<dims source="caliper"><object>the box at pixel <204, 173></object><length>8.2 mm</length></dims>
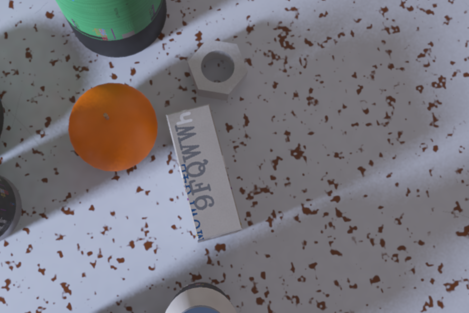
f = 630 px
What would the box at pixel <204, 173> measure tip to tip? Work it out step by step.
8.2 mm can't be right, so I'll go by the picture.
Distance from the camera: about 39.2 cm
Opposite edges: (188, 109), (220, 236)
Span in pixels = sqrt((220 - 188)^2 + (236 - 109)^2) = 131 px
Real span = distance from the camera * span in pixels / focal length = 39.2 * 131 / 630 = 8.2 cm
